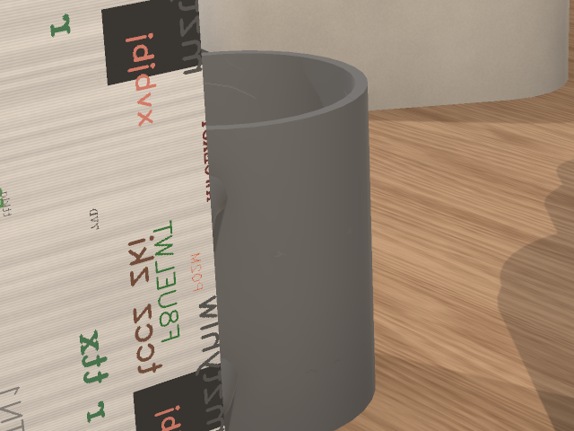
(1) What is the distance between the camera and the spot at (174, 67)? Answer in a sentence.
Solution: The spot at (174, 67) sits 0.243 metres from the camera.
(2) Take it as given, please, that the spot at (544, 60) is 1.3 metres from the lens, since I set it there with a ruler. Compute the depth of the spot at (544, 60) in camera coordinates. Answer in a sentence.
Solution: The distance from the camera to the spot at (544, 60) is 1.3 metres.
